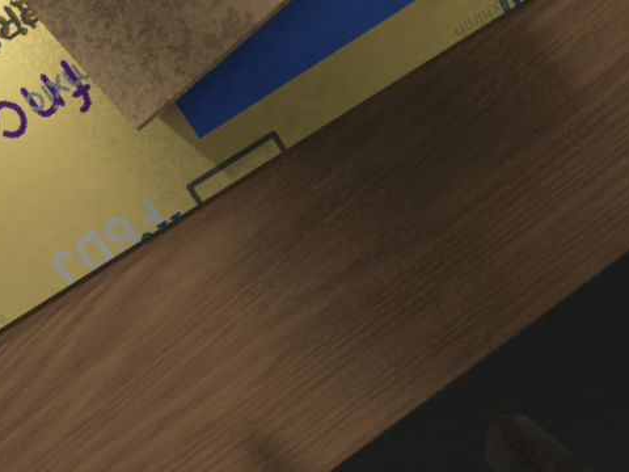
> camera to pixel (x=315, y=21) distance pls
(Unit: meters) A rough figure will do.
Approx. 0.17 m.
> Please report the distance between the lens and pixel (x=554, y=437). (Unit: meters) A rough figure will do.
Approx. 1.04 m.
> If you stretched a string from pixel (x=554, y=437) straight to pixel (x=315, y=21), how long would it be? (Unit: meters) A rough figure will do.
Approx. 1.01 m.
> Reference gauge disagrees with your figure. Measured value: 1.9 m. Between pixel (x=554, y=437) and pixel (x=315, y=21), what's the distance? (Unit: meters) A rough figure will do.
1.9 m.
